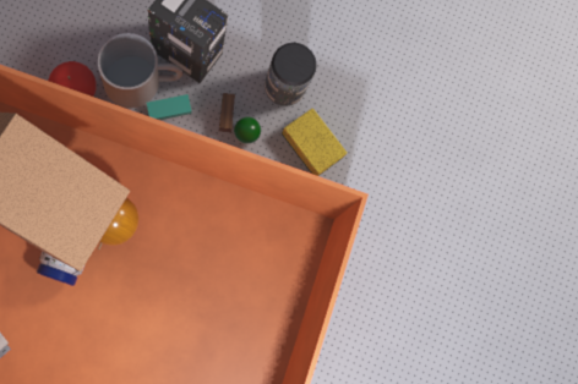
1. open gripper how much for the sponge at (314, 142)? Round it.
roughly 9 centimeters
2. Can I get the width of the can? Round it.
roughly 6 centimeters
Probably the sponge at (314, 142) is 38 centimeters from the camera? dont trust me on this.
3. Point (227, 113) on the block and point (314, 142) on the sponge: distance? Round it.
roughly 14 centimeters
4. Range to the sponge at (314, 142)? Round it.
roughly 134 centimeters
